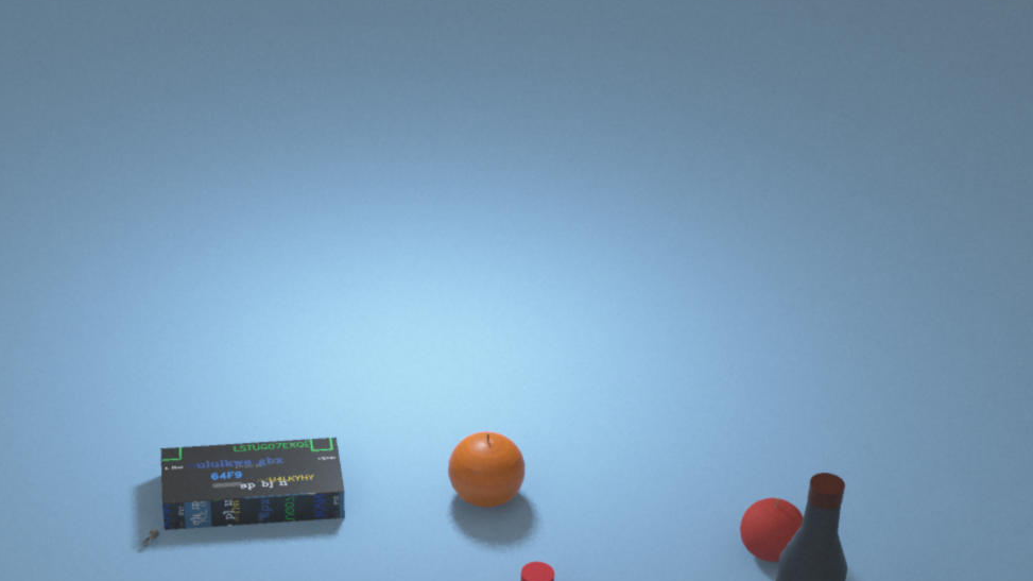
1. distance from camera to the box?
The camera is 2.04 m from the box.
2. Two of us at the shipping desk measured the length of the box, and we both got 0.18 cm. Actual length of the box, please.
It looks closer to 0.18 m, so I'd double-check that 0.18 cm.
